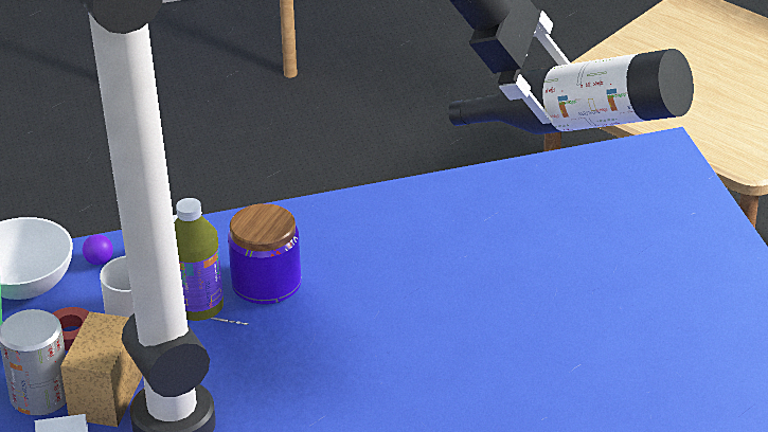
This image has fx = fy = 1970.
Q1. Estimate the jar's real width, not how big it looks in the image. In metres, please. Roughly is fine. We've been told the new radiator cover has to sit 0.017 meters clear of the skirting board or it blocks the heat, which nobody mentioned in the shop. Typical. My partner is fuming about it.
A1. I'd estimate 0.1 meters.

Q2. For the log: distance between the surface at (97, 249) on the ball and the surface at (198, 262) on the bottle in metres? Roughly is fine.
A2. They're about 0.2 meters apart.

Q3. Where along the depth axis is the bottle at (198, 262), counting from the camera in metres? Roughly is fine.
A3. Somewhere near 2.4 meters.

